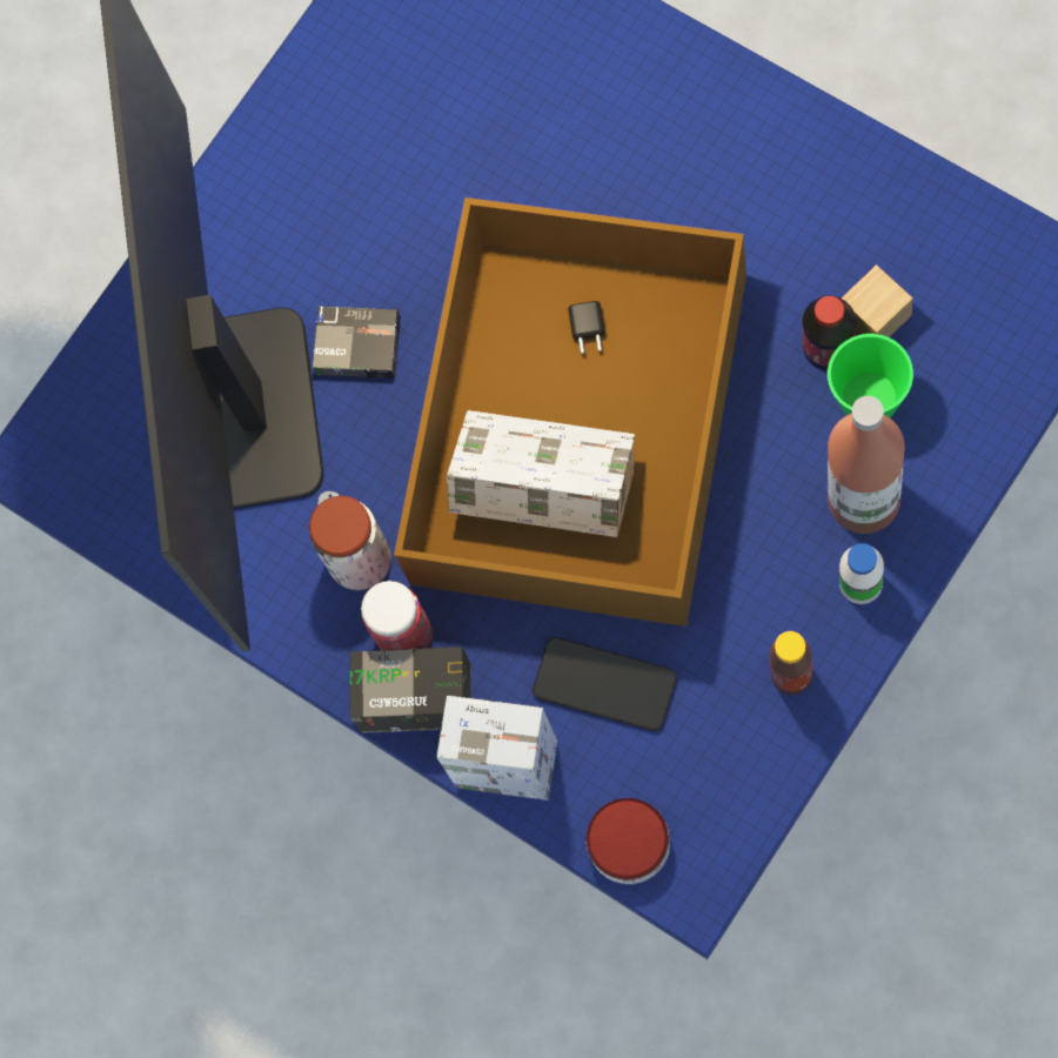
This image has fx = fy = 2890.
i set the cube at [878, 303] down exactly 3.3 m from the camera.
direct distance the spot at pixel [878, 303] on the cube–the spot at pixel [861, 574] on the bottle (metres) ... 0.3
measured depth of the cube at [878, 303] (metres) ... 3.3
